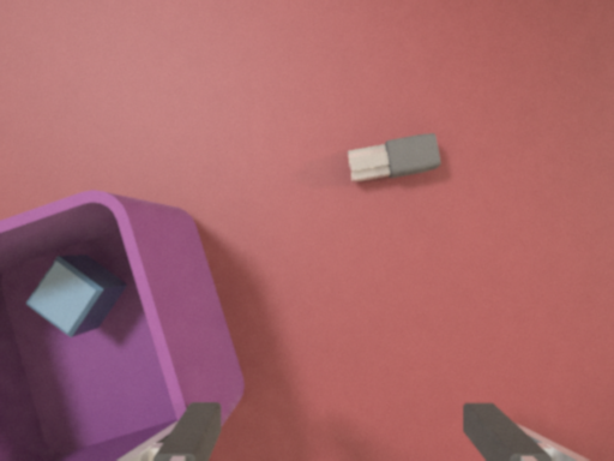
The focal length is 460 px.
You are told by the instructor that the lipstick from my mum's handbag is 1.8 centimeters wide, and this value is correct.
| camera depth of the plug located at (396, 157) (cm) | 18 |
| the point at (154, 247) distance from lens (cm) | 15 |
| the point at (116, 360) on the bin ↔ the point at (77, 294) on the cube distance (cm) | 4 |
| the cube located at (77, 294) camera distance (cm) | 17 |
